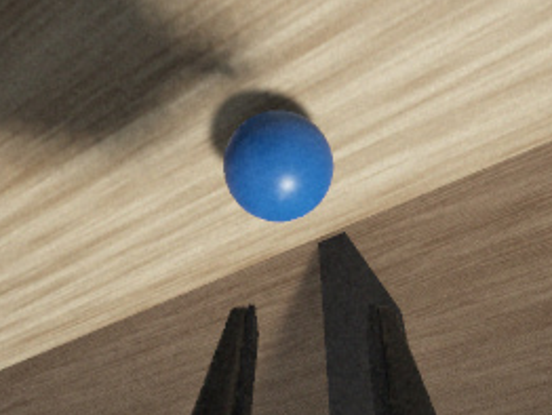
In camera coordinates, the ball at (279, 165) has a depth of 0.153 m.
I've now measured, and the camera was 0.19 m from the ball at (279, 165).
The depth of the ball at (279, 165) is 0.19 m.
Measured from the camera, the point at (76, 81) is 0.217 m away.
